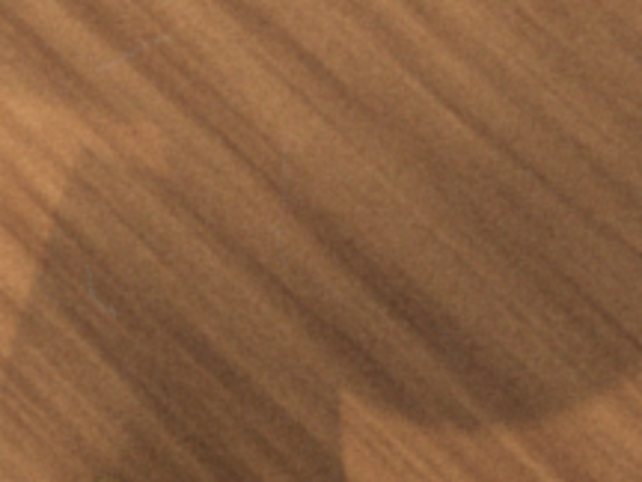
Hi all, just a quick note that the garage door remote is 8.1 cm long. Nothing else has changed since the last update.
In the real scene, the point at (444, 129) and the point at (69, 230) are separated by 5 cm, point to point.
